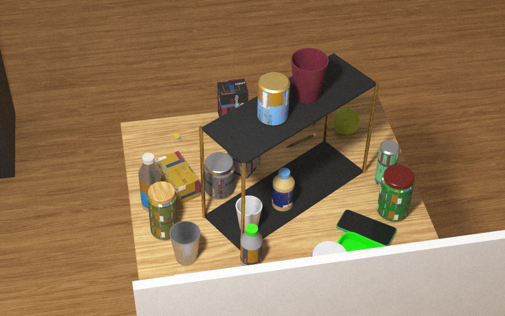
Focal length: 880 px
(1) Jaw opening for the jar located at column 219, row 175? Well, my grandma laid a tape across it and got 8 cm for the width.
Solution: 8 cm wide.
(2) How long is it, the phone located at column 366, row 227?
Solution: It's 15 cm long.
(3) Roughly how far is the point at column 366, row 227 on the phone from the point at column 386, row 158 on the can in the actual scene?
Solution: Straight line: 19 cm.
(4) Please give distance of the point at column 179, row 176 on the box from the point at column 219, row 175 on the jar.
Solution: Straight line: 11 cm.
